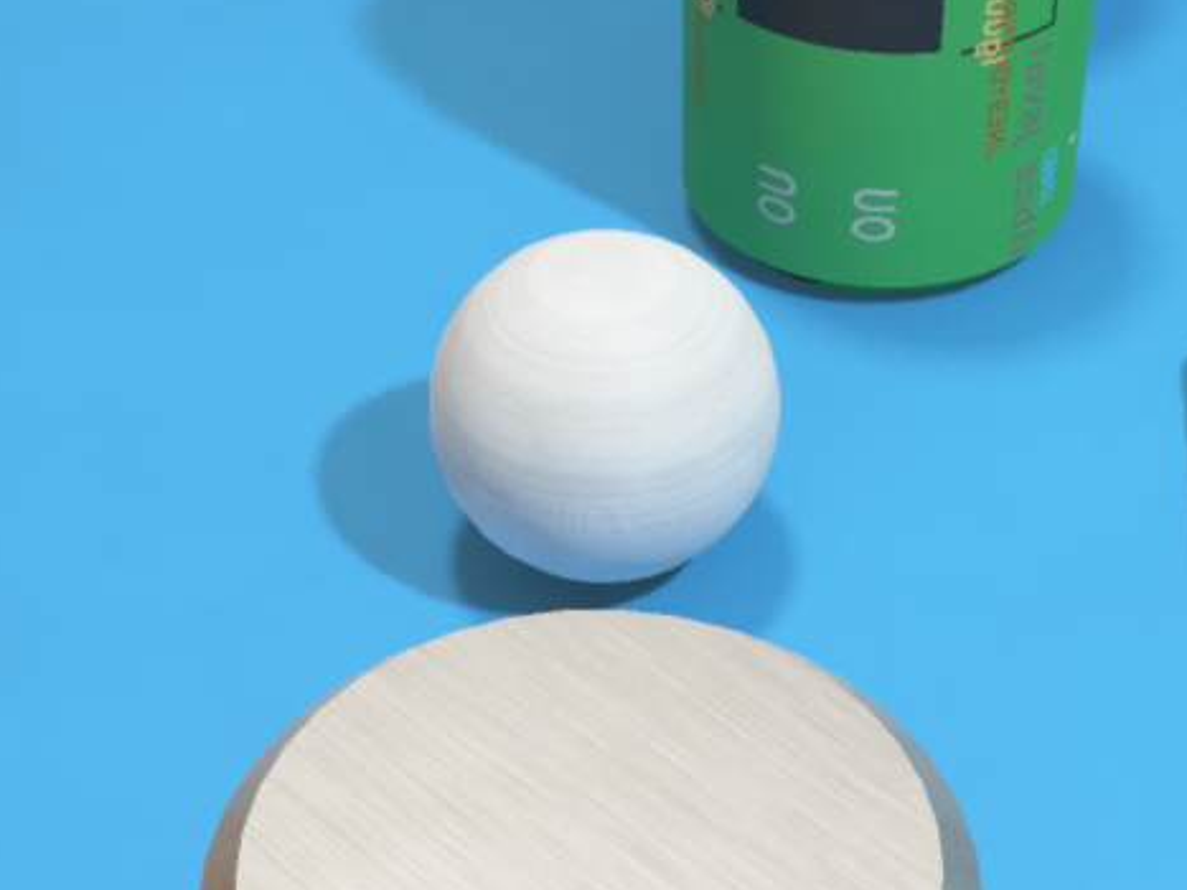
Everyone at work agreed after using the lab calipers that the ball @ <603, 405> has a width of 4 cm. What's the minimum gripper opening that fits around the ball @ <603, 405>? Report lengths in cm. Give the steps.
Actual span ≈ 4.0 cm (as stated)
No estimate is needed, so the answer is 4.0 cm.
